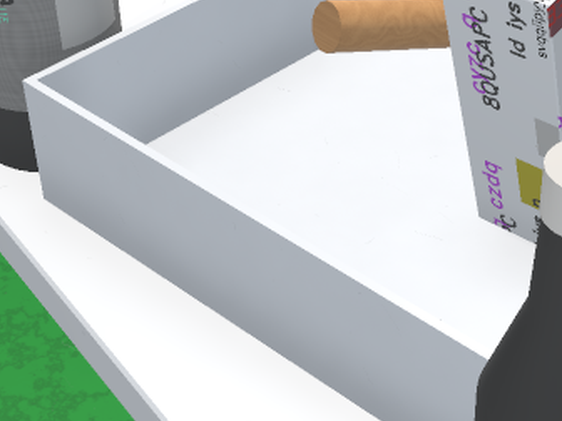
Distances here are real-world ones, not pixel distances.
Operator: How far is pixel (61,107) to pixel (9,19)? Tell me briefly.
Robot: Somewhere around 6 cm.
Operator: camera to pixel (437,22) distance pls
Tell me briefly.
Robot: Around 74 cm.
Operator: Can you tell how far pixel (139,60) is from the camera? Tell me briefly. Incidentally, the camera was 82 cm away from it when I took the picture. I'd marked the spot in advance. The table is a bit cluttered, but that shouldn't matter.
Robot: It's 82 cm away.
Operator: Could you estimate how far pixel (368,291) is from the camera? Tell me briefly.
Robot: The camera is 63 cm from pixel (368,291).
